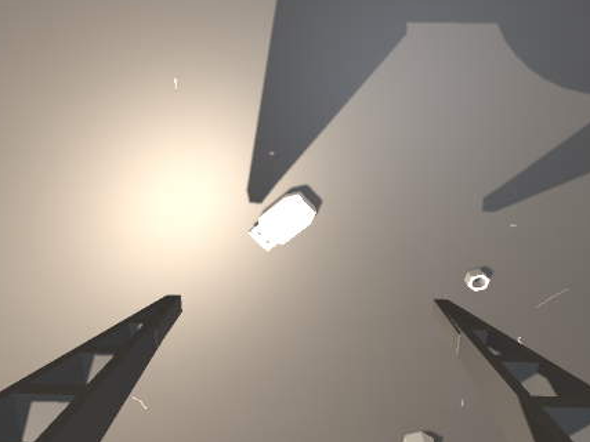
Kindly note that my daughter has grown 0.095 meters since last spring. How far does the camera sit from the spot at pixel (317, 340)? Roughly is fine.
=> The camera is separated from the spot at pixel (317, 340) by 0.22 meters.
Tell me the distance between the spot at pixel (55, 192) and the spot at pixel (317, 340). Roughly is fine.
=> The spot at pixel (55, 192) and the spot at pixel (317, 340) are 0.17 meters apart.
